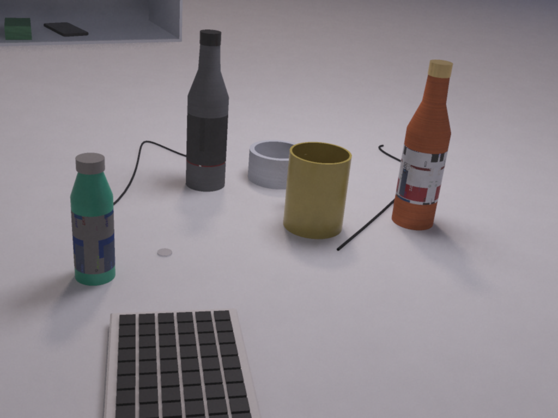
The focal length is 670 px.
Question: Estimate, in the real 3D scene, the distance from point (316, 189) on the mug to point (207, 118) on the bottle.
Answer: 204 millimetres

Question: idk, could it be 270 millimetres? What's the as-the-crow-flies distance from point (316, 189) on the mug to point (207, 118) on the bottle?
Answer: 204 millimetres

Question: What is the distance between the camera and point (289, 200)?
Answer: 891 millimetres

